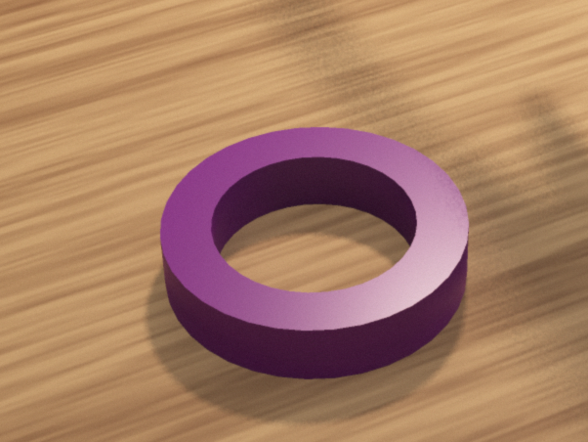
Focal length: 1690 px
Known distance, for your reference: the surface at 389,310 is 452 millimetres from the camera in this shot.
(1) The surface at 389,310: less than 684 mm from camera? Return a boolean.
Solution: True
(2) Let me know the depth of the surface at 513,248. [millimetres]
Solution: 496 mm from the camera.
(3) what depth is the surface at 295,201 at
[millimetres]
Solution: The camera is 513 mm from the surface at 295,201.
